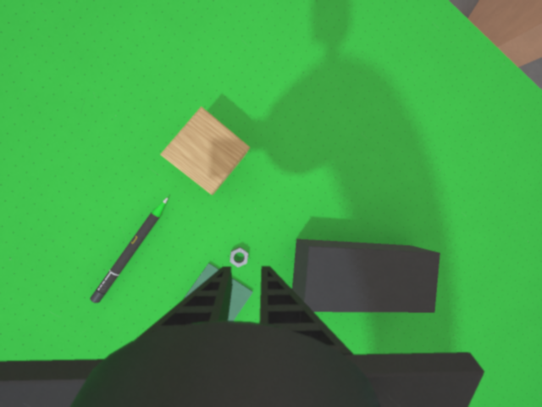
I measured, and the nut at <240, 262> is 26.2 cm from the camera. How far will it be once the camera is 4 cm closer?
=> 22.2 cm
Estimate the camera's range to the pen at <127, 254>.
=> 24.1 cm
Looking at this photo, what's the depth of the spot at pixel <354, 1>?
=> 28.4 cm
